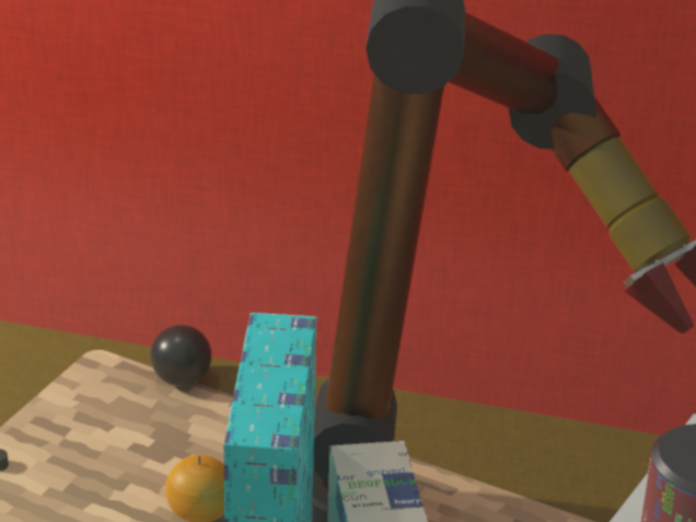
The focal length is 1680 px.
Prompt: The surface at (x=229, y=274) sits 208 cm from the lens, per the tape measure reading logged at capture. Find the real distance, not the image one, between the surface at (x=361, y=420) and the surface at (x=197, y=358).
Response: 29 cm

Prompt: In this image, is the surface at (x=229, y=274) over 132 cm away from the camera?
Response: Yes

